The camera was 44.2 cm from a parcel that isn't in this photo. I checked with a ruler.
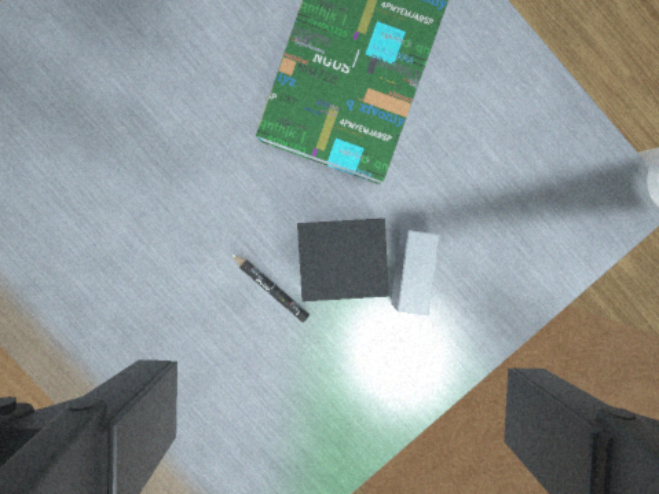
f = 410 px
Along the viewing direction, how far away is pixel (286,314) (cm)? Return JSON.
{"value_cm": 50.3}

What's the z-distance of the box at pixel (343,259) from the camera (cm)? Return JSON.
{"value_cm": 40.8}

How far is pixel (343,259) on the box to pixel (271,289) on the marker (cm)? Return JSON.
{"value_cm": 12.1}

